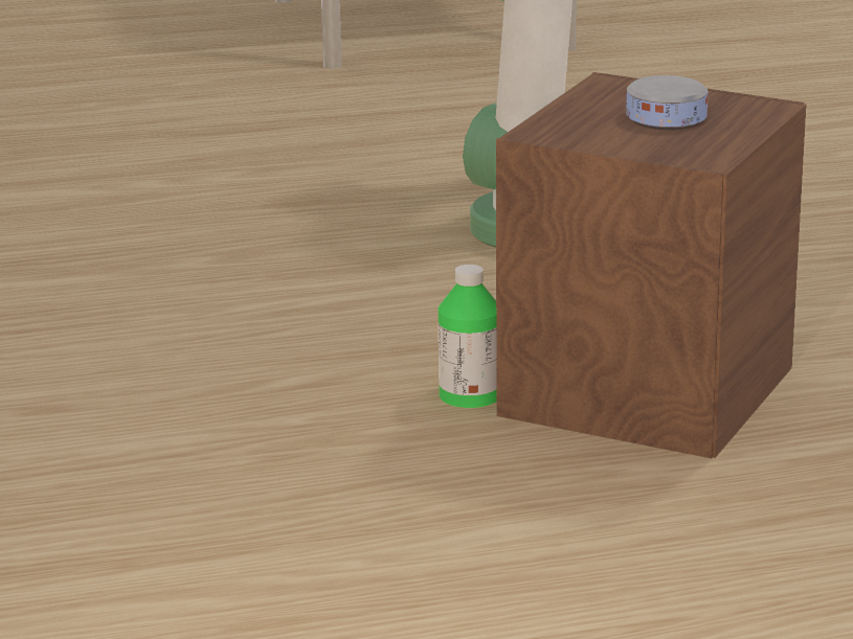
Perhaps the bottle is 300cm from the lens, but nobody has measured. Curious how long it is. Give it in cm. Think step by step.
Depth ~ 256.5 cm
Edge pixels: (466, 265), (466, 407)
Apparent size = 407 - 265 = 142 px
Focal length ~ 2390 px
True size = depth * apparent size / focal length = 256.5 * 142 / 2390 = 15.2 cm
